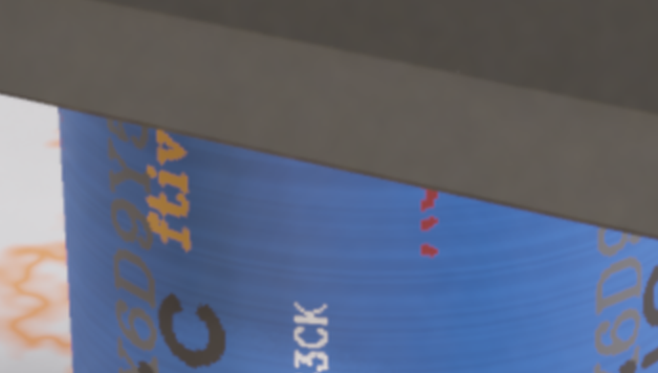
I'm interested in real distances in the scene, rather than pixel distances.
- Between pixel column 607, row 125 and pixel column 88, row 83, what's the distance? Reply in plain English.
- The Euclidean distance from pixel column 607, row 125 to pixel column 88, row 83 measures 5.1 cm.
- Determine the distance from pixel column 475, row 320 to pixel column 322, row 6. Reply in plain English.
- The straight-line distance between pixel column 475, row 320 and pixel column 322, row 6 is 10.2 cm.
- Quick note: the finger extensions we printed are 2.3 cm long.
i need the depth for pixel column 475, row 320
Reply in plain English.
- The depth of pixel column 475, row 320 is 36 cm.
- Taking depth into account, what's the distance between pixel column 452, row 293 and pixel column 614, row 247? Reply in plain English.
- Taking depth into account, pixel column 452, row 293 and pixel column 614, row 247 are 2.1 cm apart.
